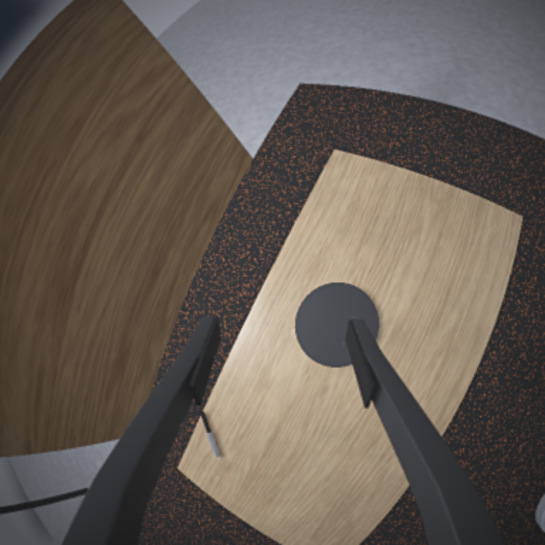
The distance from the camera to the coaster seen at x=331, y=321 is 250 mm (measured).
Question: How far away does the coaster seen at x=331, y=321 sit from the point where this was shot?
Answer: 250 mm

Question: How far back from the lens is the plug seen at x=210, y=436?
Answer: about 264 mm

